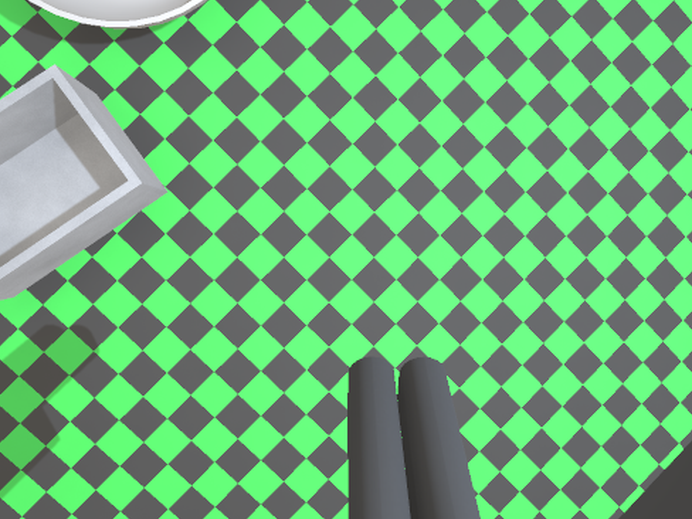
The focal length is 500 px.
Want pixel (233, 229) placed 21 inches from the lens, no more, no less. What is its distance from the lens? The camera is 12.9 inches from pixel (233, 229).
